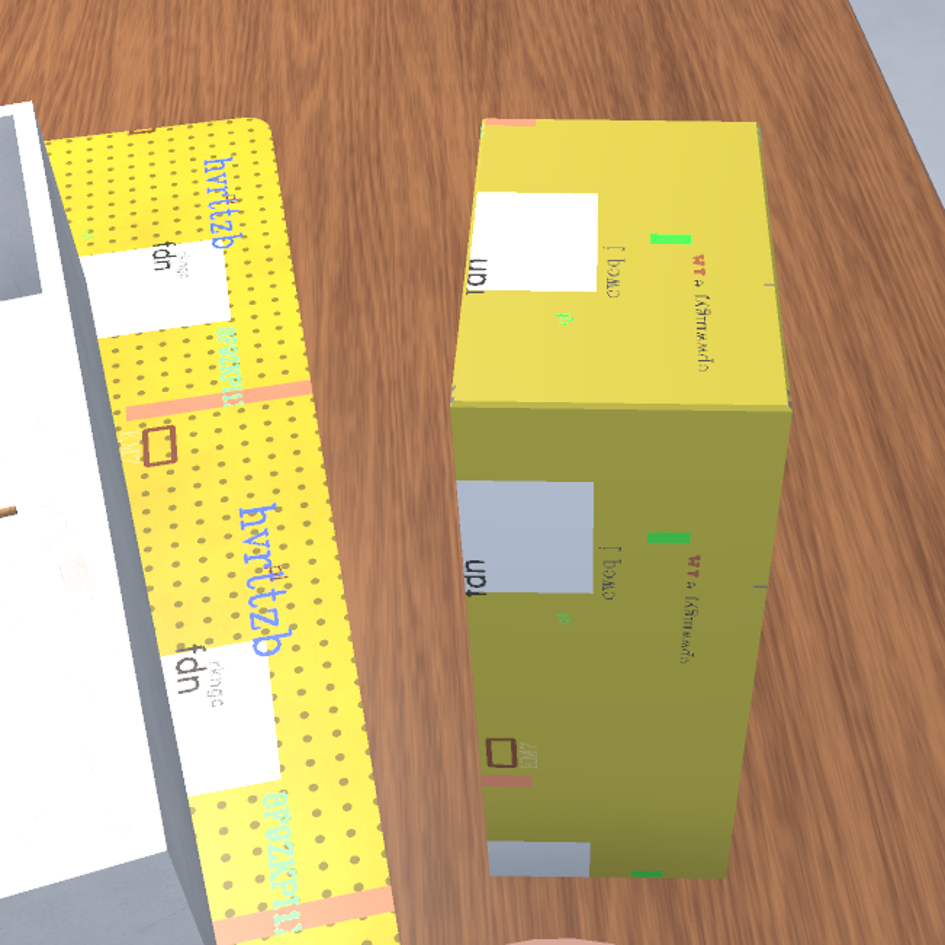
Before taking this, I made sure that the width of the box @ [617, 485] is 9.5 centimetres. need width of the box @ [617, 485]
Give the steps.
Real size = 9.5 cm, as given
No estimate is needed, so the answer is 9.5 cm.
